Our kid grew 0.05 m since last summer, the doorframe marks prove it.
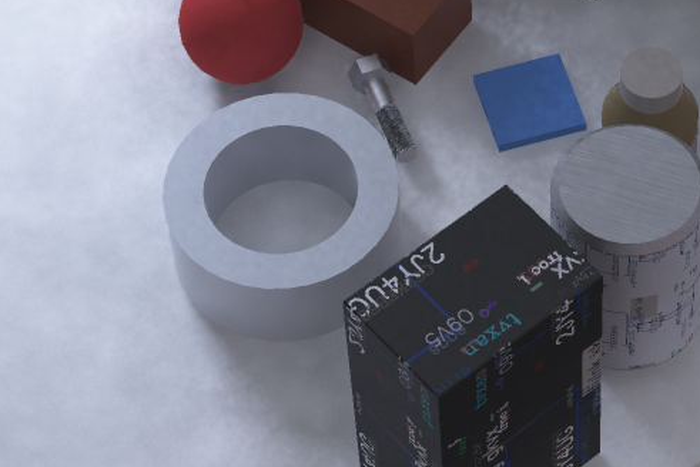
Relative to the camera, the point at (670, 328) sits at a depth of 1.56 m.
